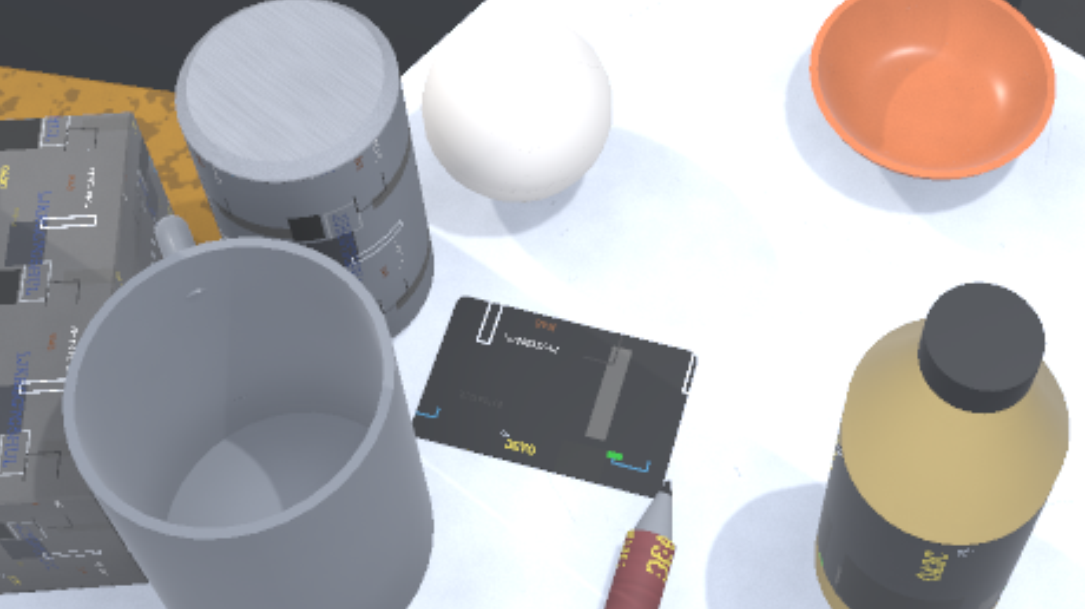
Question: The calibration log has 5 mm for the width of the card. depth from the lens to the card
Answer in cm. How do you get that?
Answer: 5 mm can't be right, so I'll go by the picture.
Physical size ~ 5.2 cm
Edges: (535, 468), (572, 324)
Apparent size = sqrt((572 - 535)**2 + (468 - 324)**2) = 149 px
Focal length ~ 1830 px
Distance from the camera = focal length * physical size / apparent size = 1830 * 5.2 / 149 = 63.9 cm
